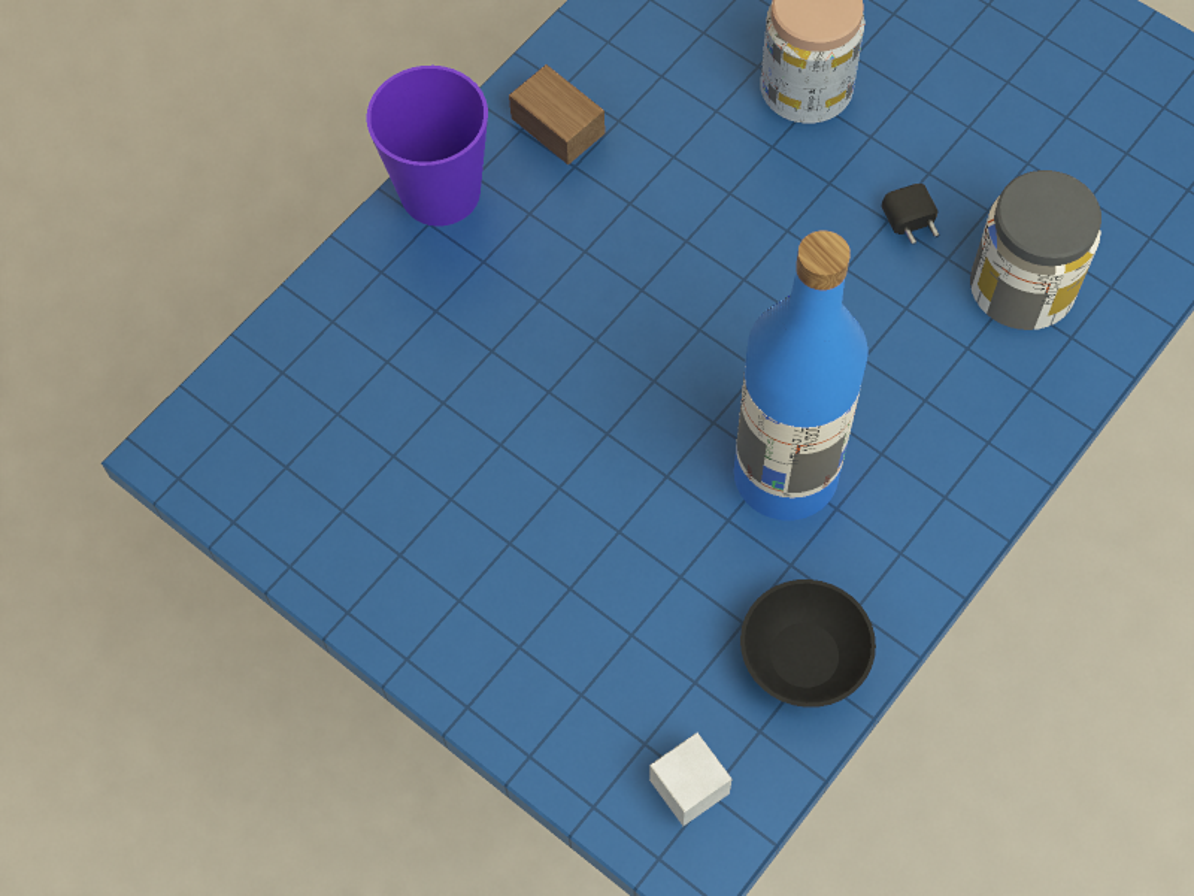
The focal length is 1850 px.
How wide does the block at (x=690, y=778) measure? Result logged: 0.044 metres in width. 0.044 metres
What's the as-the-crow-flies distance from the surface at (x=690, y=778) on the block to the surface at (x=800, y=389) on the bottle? It comes to 0.268 metres.
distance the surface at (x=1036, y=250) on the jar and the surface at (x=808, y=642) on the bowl I get 0.32 metres.
